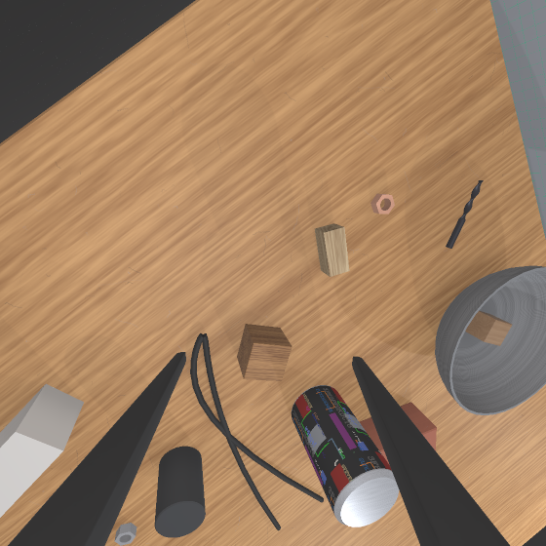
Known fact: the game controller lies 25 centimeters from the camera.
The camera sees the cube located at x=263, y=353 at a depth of 29 centimeters.
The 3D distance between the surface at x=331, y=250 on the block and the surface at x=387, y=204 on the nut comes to 8 centimeters.
